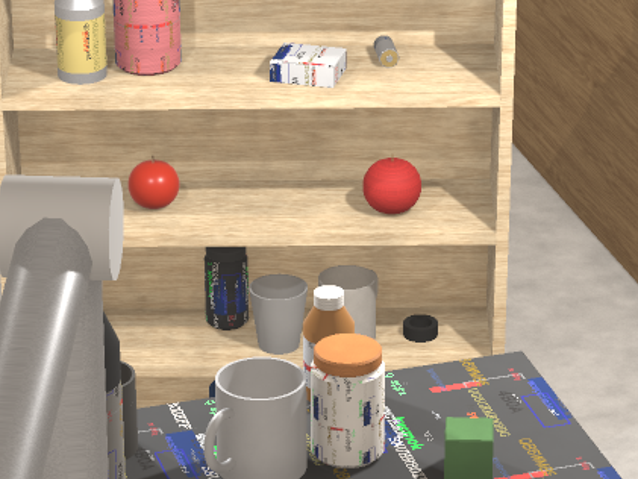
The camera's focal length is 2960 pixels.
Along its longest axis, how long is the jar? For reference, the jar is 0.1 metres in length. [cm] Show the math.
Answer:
Real size = 10.0 cm (your figure)
There's nothing to calculate: the length is 10.0 cm.
